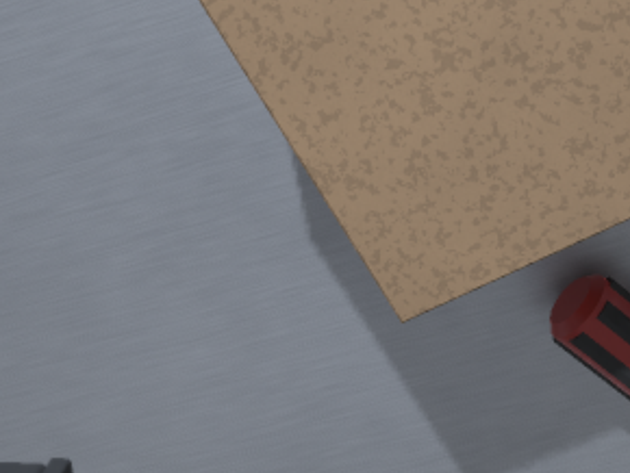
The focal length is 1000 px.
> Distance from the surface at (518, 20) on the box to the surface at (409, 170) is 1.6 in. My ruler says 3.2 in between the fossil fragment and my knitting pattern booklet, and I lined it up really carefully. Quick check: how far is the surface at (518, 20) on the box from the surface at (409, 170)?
1.6 in
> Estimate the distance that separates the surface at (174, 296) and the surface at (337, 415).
2.7 in
